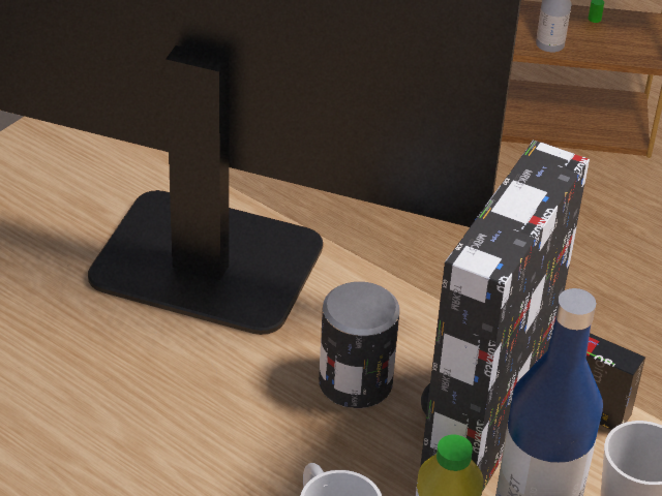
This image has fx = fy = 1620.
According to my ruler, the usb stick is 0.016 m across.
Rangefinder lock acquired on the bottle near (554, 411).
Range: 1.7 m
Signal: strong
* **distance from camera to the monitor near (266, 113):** 2 m
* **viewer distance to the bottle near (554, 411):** 1.7 m
